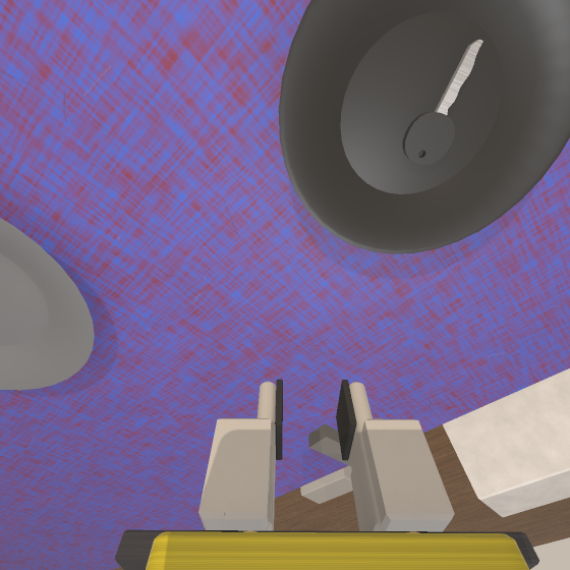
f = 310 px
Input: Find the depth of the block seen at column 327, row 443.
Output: Approximately 310 mm.
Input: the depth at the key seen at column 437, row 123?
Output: Approximately 158 mm.
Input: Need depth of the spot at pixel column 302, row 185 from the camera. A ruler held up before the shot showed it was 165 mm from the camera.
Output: The stated value is 165 mm.
